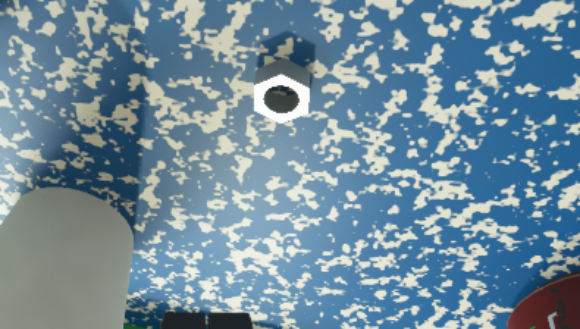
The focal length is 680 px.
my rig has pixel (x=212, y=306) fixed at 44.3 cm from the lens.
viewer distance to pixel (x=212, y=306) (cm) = 44.3
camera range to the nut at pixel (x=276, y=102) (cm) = 31.5
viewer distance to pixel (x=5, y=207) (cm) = 39
